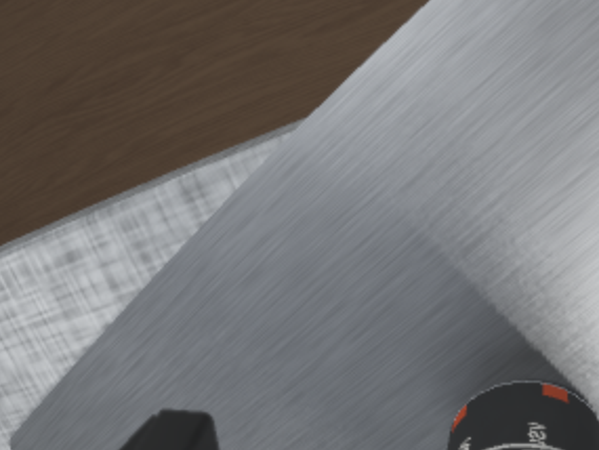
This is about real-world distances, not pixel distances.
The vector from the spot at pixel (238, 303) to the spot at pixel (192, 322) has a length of 0.025 m.
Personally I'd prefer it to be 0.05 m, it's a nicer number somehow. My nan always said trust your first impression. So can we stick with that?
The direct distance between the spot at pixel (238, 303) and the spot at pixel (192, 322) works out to 0.025 m.
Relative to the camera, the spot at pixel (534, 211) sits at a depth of 0.292 m.
